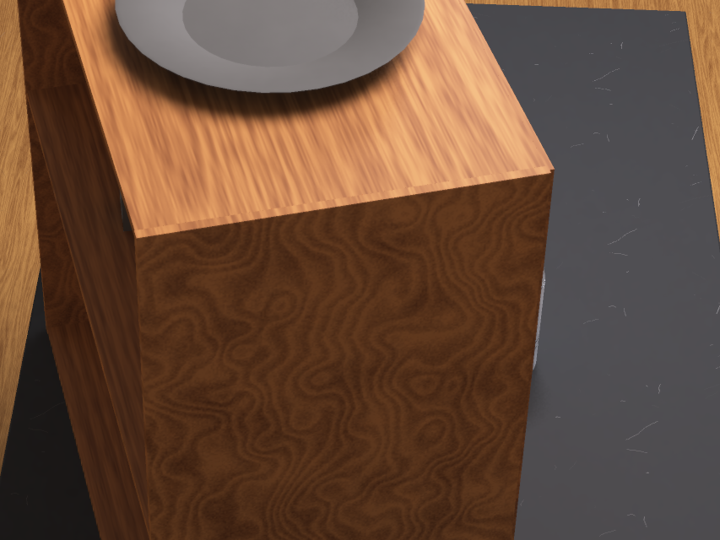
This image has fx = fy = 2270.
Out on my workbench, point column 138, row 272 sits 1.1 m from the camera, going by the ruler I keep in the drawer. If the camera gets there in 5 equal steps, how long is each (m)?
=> 0.22 m
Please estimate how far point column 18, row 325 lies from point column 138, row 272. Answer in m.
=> Approximately 1.33 m
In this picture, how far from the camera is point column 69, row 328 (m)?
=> Approximately 1.67 m
